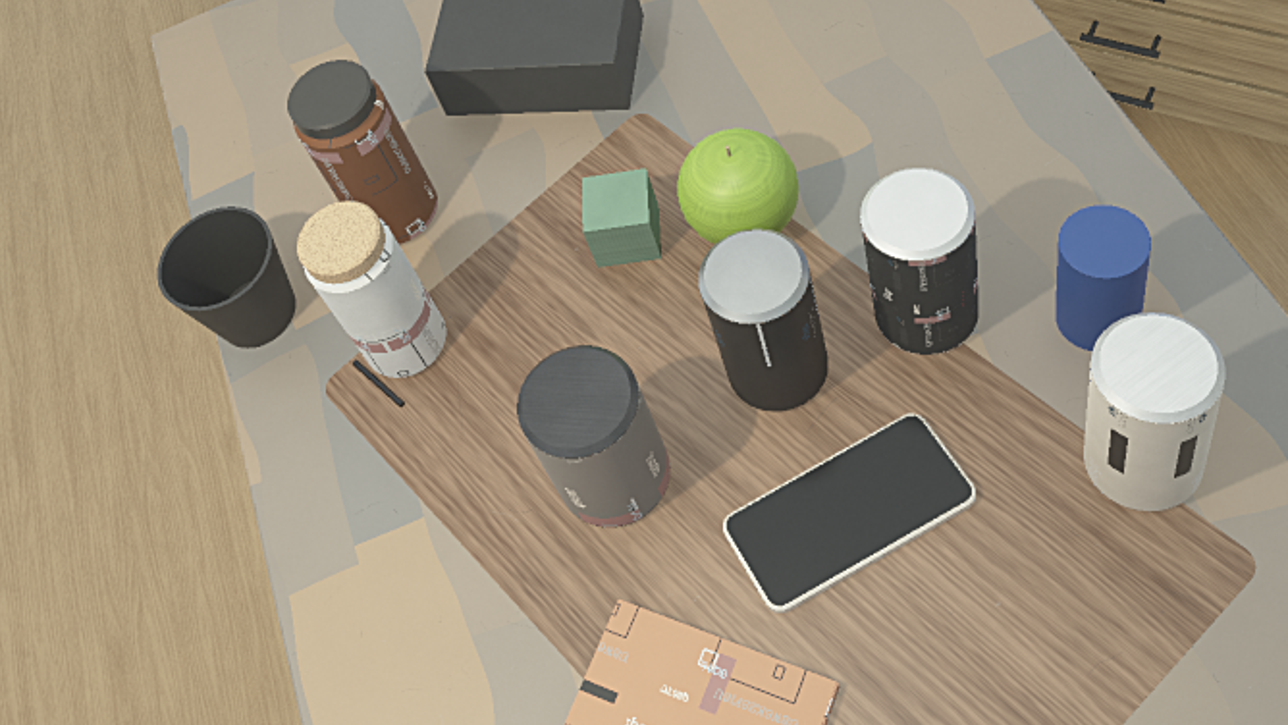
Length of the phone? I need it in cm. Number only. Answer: 14.2
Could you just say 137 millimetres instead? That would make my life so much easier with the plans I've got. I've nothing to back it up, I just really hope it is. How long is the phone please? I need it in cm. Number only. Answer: 14.2
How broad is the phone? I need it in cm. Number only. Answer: 6.7
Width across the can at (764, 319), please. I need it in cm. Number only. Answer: 6.2
